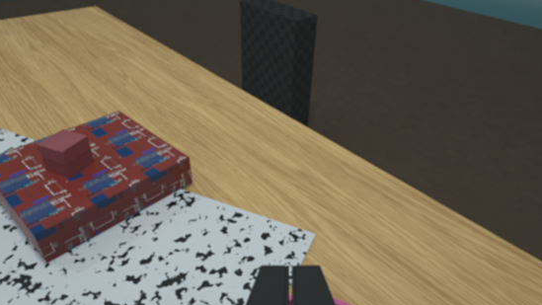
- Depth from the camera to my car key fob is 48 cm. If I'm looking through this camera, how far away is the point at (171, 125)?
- 50.7 cm
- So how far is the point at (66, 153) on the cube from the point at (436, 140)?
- 194.9 cm
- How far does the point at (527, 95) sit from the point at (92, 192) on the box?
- 282.6 cm
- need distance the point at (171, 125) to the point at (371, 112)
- 187.5 cm
